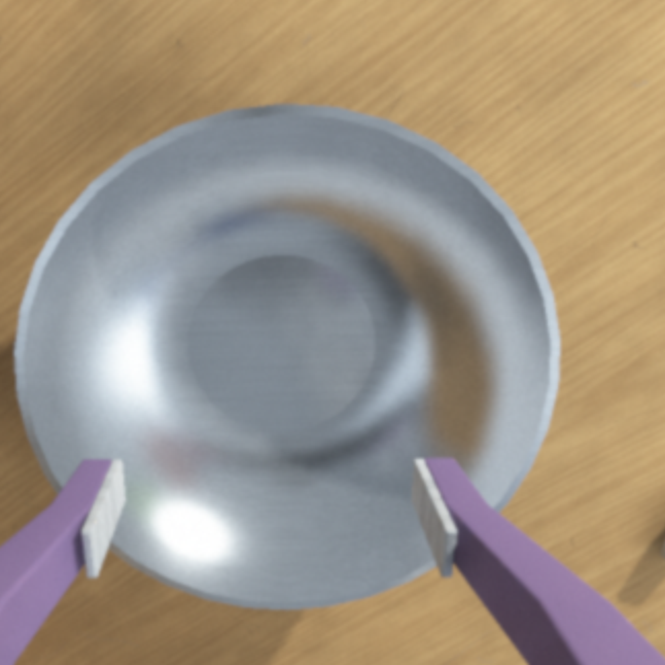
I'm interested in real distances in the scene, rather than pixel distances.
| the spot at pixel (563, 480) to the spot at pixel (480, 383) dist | 79 mm |
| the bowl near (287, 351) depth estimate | 251 mm |
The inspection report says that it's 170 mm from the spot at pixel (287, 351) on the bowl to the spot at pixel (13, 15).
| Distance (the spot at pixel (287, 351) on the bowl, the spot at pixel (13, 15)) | 170 mm |
